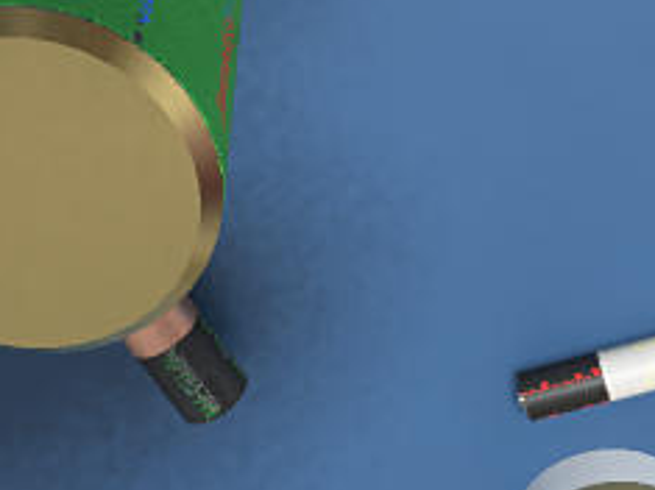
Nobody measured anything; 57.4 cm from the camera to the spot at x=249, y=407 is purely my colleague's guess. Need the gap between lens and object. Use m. 0.47 meters.
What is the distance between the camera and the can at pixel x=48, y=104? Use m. 0.302 meters.
